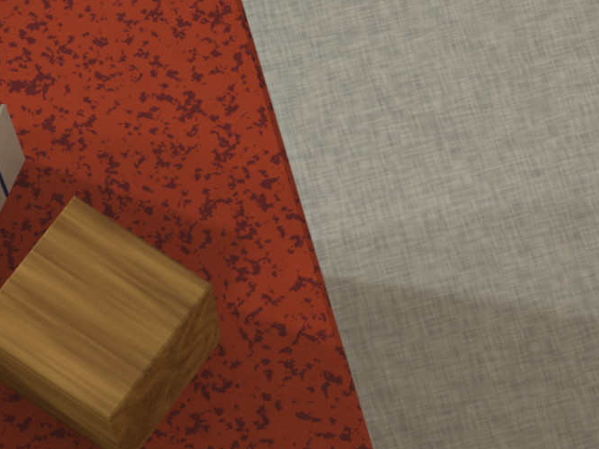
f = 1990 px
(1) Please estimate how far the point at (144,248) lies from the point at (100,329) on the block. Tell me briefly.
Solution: Just about 25 mm.
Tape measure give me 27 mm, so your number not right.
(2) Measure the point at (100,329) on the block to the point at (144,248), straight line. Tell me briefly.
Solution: 27 mm
